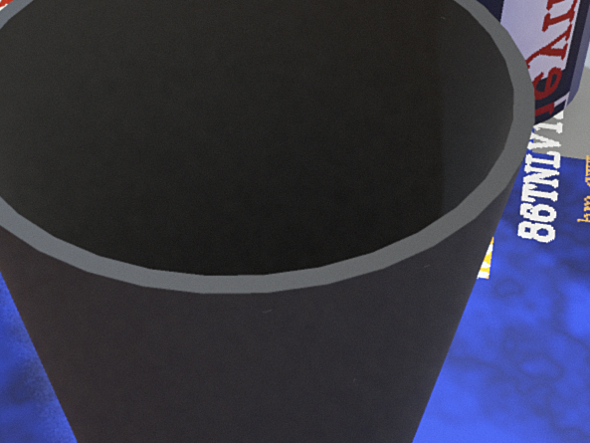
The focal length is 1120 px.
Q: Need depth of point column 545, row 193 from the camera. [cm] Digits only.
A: 30.3
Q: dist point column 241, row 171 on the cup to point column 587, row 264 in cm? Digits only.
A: 10.3
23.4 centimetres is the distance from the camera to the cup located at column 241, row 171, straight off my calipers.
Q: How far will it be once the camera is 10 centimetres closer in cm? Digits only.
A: 13.4
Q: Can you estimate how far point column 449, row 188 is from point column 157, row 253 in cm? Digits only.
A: 6.9
